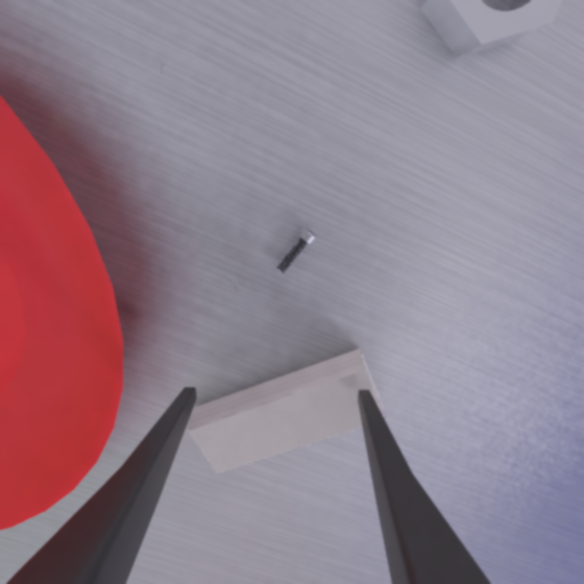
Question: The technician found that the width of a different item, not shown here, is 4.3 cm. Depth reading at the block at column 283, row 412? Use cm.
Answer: about 14.9 cm

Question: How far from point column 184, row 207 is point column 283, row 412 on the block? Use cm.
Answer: about 8.8 cm

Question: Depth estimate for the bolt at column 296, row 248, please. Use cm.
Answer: about 13.6 cm

